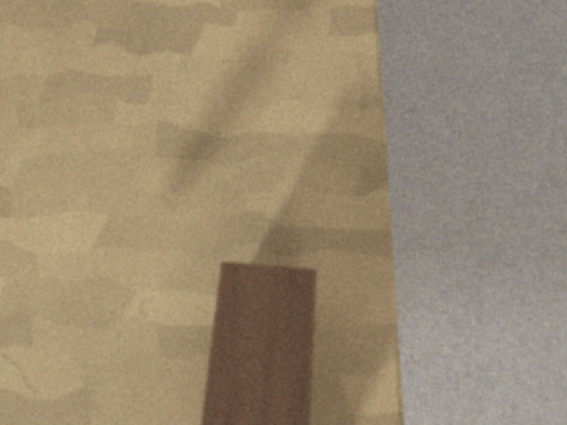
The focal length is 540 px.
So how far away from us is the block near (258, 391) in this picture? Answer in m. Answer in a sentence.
The z-distance from the camera to the block near (258, 391) is 0.12m.

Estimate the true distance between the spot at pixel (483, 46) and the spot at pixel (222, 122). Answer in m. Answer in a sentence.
The vector from the spot at pixel (483, 46) to the spot at pixel (222, 122) has a length of 1.371m.

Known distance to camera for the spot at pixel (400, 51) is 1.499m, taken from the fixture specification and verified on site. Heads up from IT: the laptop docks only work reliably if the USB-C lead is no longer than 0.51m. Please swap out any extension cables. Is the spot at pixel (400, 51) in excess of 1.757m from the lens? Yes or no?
No

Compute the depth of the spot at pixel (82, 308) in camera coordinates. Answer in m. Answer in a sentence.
The z-distance from the camera to the spot at pixel (82, 308) is 0.179m.

